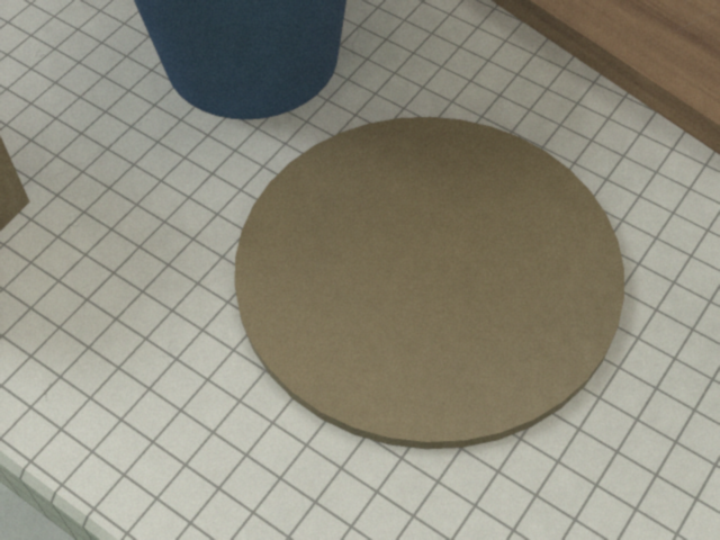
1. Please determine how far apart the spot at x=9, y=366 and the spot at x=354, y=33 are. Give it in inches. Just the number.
5.5
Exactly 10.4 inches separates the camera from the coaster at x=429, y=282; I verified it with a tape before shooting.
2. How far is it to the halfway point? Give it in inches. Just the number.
5.2
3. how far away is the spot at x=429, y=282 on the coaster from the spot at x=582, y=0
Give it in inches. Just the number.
4.2
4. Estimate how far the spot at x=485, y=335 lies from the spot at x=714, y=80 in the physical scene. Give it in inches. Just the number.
4.1
